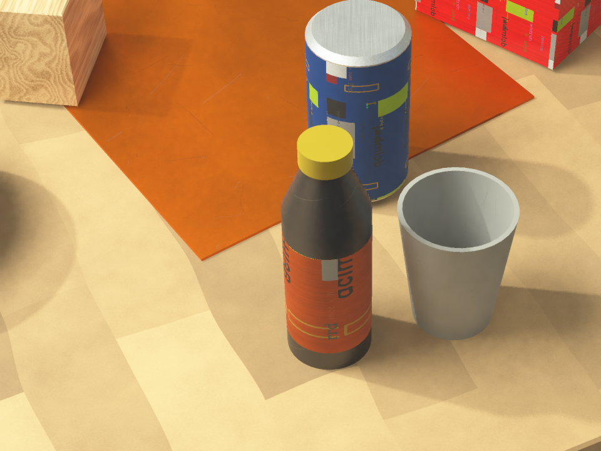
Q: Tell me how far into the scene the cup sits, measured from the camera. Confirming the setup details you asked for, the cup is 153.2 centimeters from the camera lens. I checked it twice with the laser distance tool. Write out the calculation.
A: Distance from the camera ≈ 153.2 cm, as given
Answer: 153.2 cm
